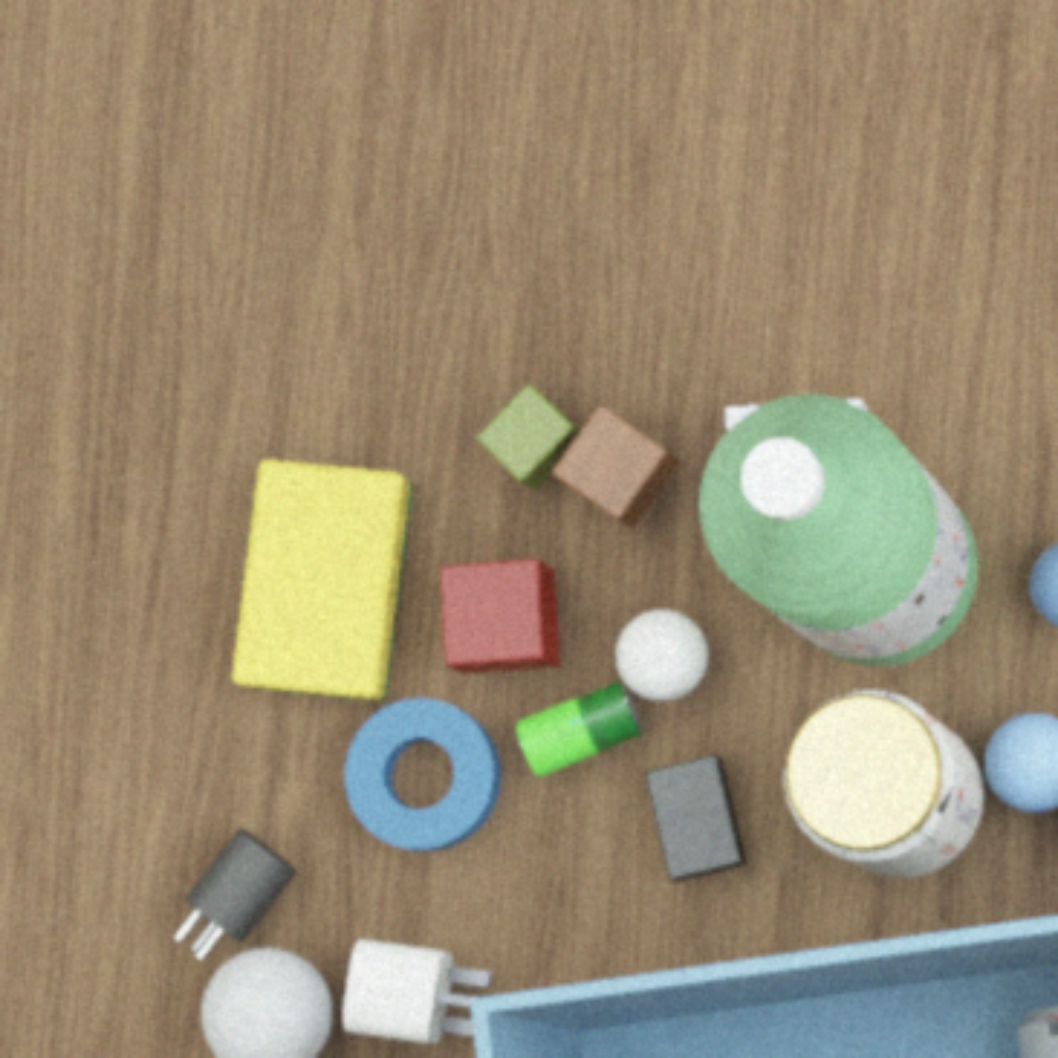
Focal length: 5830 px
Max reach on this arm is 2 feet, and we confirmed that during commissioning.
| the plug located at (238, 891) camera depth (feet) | 8 |
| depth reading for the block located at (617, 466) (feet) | 8 |
